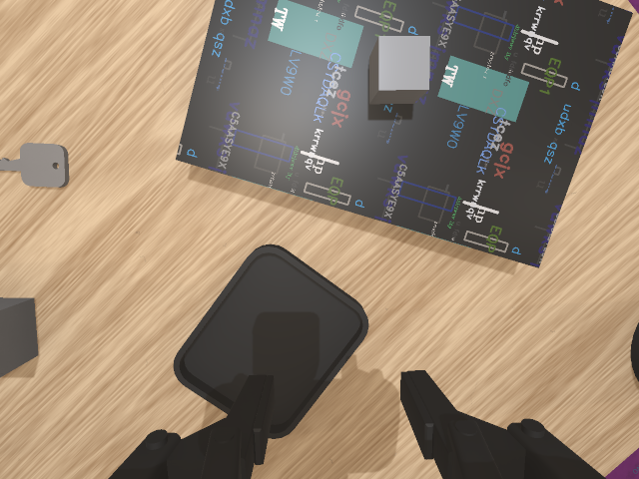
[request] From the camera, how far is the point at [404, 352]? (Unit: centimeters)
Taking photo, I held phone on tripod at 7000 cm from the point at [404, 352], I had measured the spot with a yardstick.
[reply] That 7000 cm doesn't fit this picture. I'd estimate 23.6 cm.
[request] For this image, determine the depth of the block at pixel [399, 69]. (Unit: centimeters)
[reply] 16.6 cm
